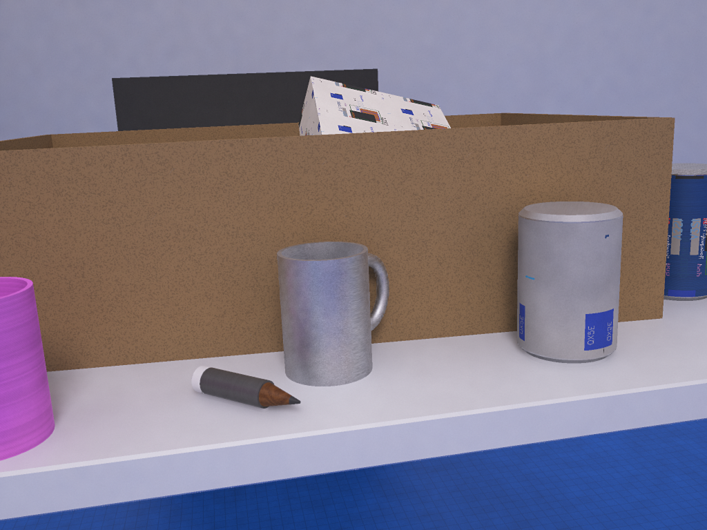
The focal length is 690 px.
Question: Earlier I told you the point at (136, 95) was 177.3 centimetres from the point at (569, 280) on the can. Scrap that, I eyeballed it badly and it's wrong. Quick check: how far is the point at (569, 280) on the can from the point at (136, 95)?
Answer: I get 171.2 centimetres.

